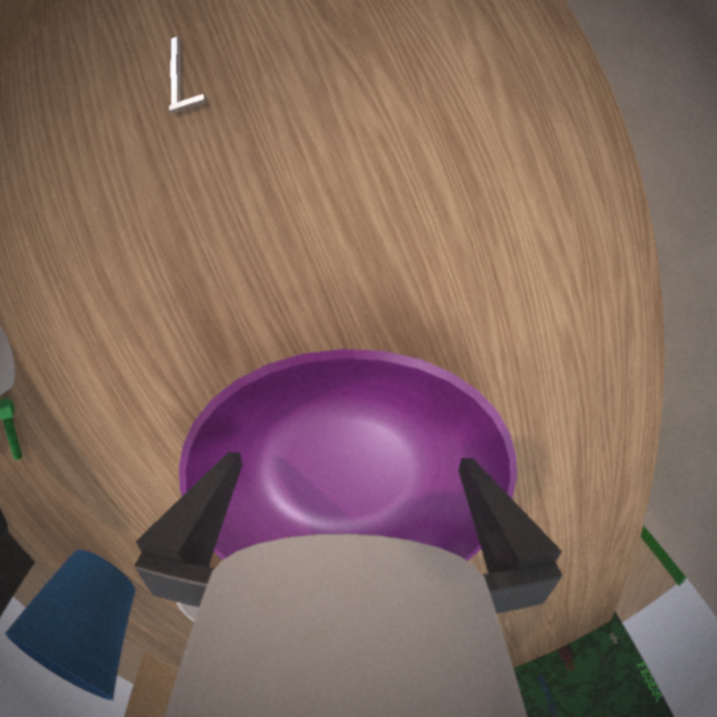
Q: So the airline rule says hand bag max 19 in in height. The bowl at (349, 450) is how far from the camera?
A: 5.9 in
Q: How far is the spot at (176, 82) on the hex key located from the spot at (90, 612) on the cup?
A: 12 in
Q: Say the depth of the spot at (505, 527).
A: 3.3 in
